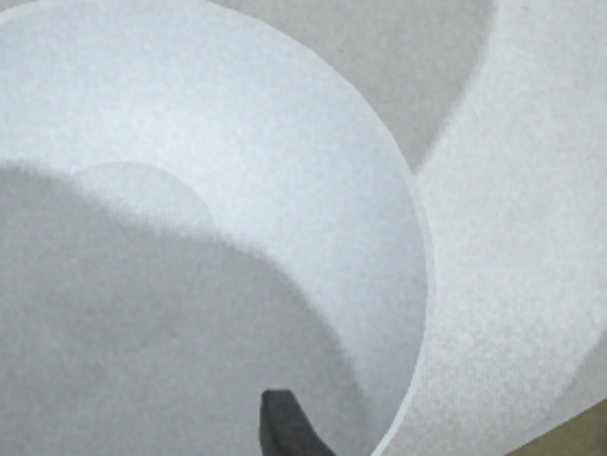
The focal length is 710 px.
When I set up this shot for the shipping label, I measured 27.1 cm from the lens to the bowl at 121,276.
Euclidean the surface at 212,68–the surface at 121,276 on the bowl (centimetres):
9.4
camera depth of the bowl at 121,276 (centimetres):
27.1
